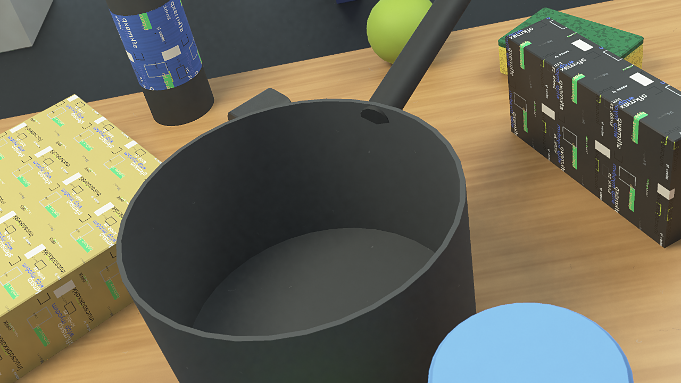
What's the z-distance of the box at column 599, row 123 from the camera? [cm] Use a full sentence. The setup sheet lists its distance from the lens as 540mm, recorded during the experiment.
The camera sees the box at column 599, row 123 at a depth of 54 centimeters.

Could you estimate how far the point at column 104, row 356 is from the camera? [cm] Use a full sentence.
The camera sees the point at column 104, row 356 at a depth of 55.6 centimeters.

